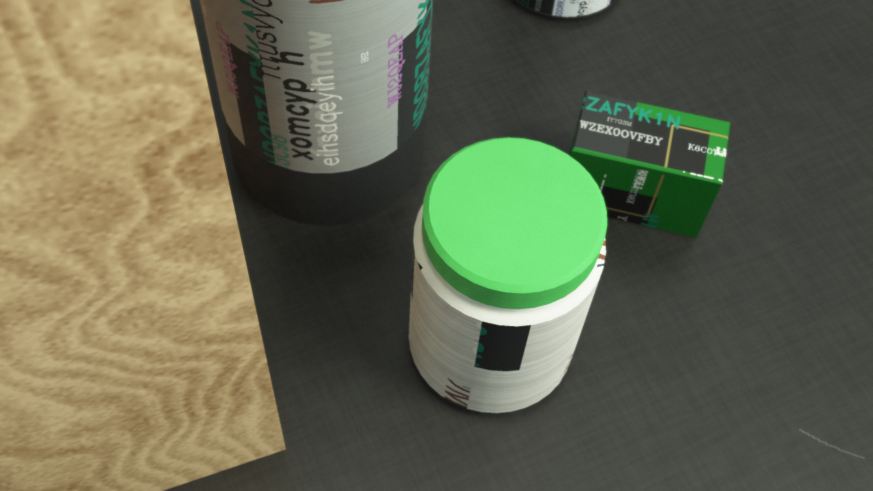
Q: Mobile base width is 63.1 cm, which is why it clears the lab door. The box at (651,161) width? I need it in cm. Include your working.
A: Distance ≈ 44.8 cm
Edges: (570, 148), (721, 181)
Apparent size = √((721 - 570)² + (181 - 148)²) = 155 px
Focal length ≈ 1090 px
Actual size = distance · apparent size / focal length = 44.8 · 155 / 1090 = 6.4 cm
